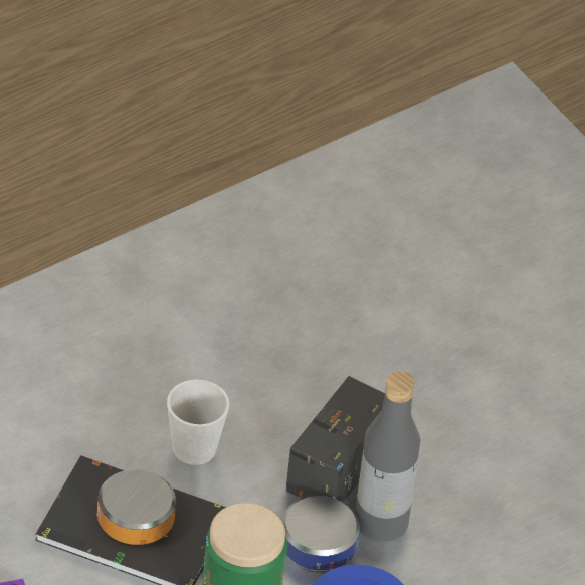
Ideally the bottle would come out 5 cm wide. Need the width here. For the bottle, the width is 6 cm.
